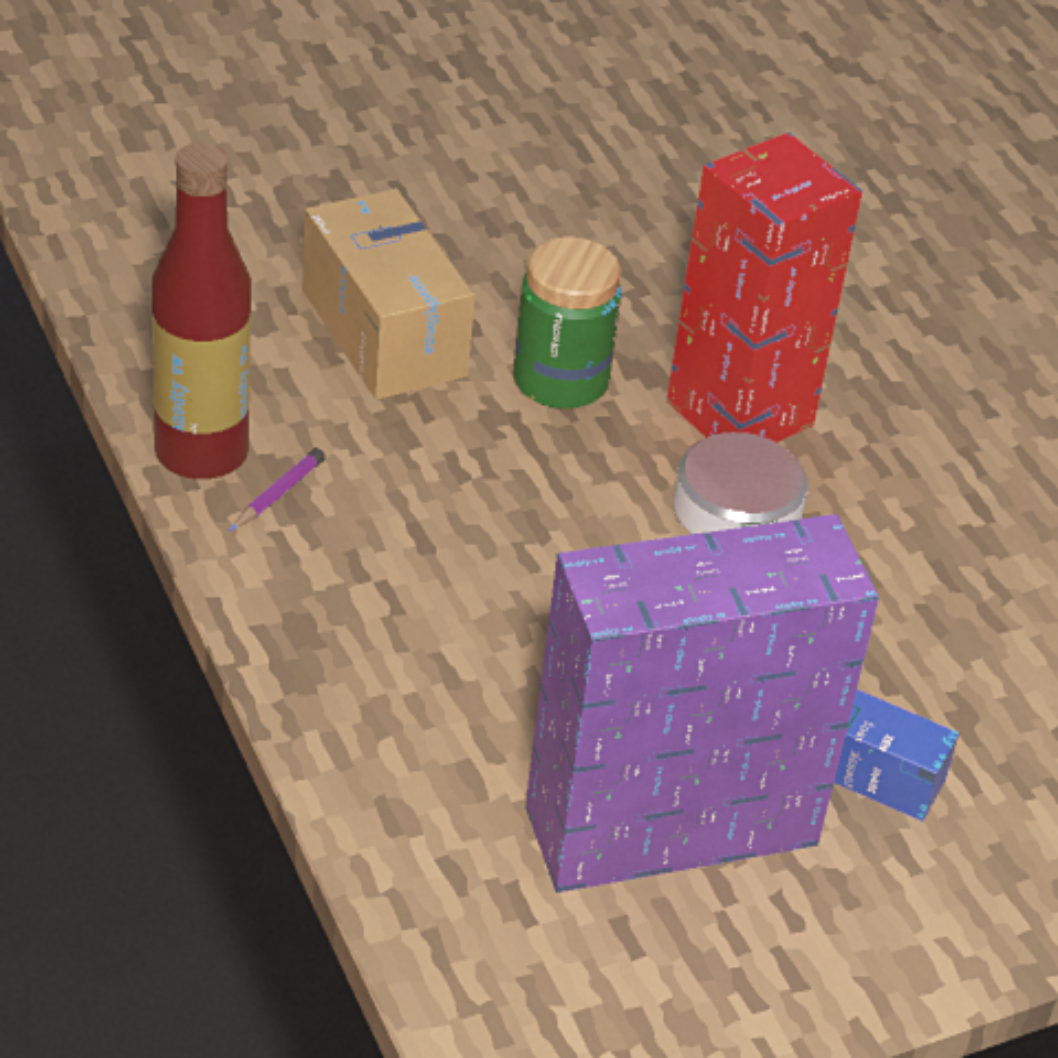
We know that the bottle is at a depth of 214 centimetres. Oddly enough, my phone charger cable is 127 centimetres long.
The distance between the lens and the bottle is 214 centimetres.
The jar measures 9 centimetres across.
